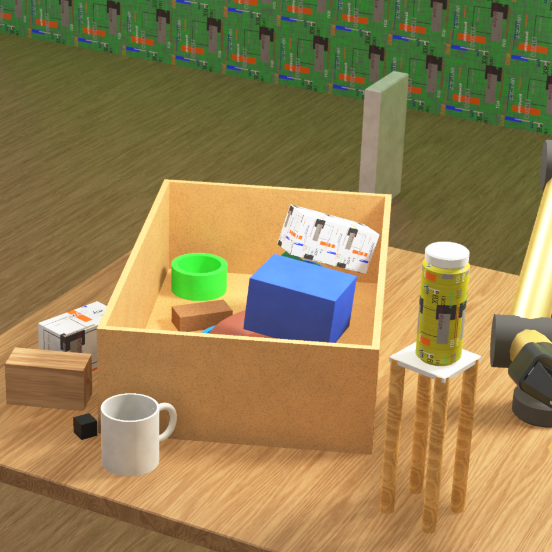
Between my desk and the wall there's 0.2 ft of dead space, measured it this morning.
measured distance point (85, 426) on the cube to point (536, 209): 9.8 ft
